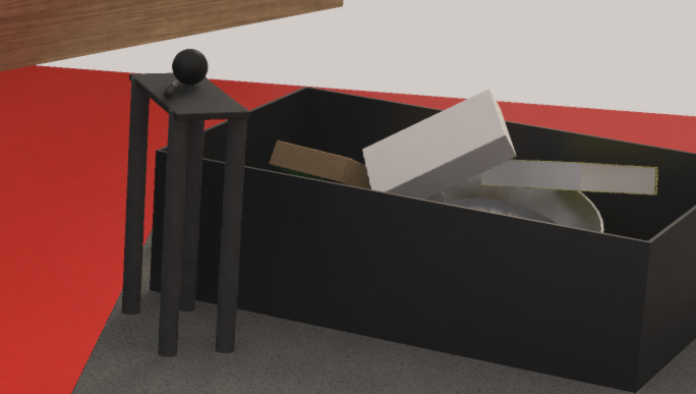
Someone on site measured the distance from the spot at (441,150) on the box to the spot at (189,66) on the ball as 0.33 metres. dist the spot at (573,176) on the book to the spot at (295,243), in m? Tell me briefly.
0.33 metres
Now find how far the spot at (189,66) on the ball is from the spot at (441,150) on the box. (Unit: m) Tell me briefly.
Using the given value, 0.33 metres.
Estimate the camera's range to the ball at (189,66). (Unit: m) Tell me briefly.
Depth: 2.82 metres.
